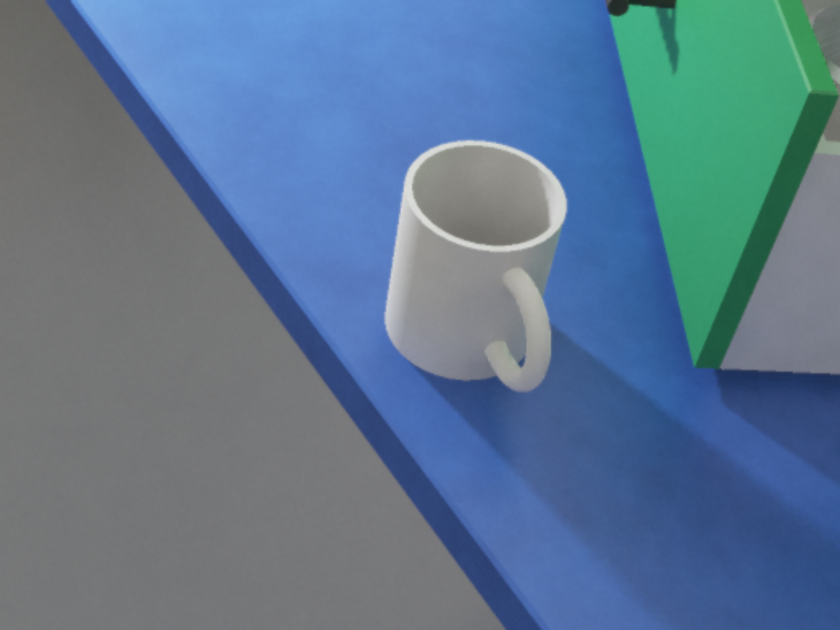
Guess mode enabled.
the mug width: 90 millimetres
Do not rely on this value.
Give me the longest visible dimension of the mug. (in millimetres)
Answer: Approximately 103 millimetres
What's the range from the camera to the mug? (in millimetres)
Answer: Approximately 555 millimetres
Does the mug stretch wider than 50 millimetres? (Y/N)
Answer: Y
